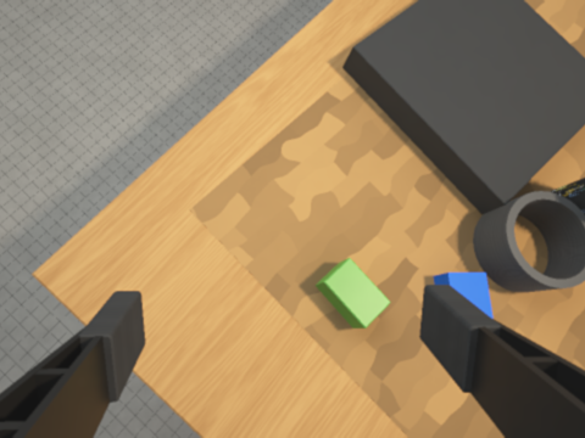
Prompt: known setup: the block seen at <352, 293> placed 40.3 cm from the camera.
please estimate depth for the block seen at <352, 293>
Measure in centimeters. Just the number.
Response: 40.3

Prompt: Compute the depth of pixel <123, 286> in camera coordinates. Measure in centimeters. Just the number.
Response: 39.3

